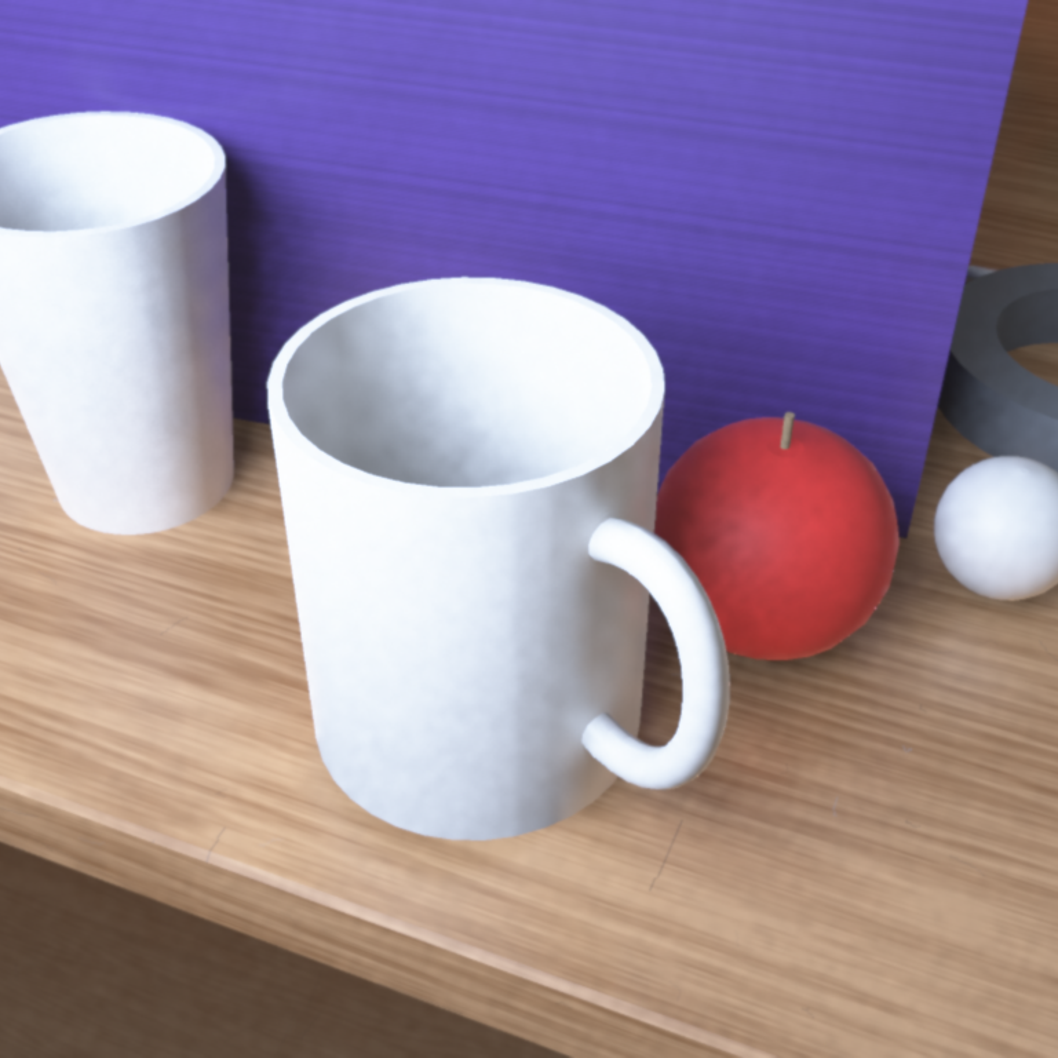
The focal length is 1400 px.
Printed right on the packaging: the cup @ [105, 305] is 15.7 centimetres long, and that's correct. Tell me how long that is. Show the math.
True size = 15.7 cm (from the question)
There's nothing to calculate: the length is 15.7 cm.
